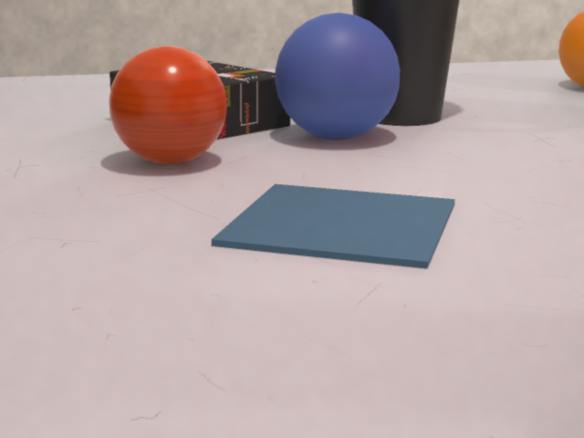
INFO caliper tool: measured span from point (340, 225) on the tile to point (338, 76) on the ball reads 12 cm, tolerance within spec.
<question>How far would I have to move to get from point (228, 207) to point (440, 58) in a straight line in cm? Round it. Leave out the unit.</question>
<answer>18</answer>
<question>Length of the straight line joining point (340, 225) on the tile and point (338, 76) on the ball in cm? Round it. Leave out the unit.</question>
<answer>12</answer>
